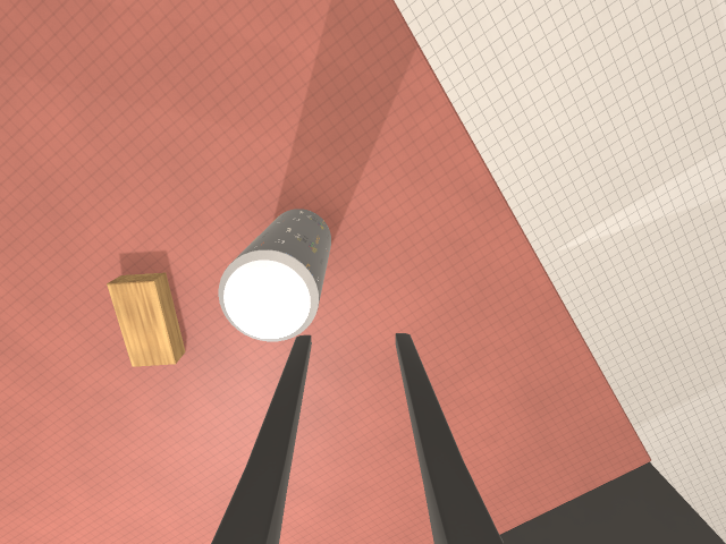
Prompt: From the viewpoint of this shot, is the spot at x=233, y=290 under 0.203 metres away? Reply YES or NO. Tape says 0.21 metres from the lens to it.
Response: NO

